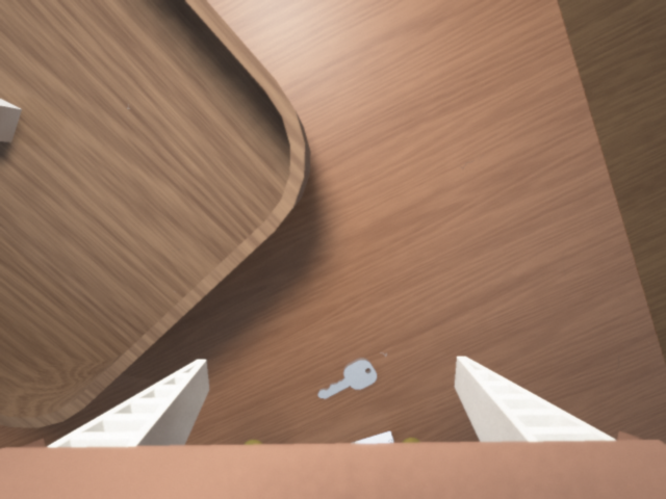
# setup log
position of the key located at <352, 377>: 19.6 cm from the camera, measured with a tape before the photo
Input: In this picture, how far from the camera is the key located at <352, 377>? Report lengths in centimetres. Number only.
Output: 19.6
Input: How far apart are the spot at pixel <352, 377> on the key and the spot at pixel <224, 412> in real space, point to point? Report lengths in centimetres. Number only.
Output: 7.8
